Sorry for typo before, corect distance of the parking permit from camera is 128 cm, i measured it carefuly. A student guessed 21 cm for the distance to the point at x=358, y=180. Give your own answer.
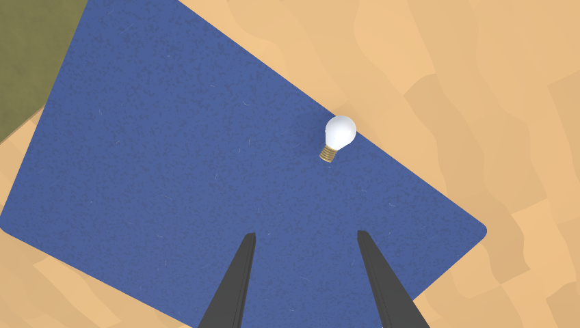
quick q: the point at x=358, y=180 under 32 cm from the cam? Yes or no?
Yes.
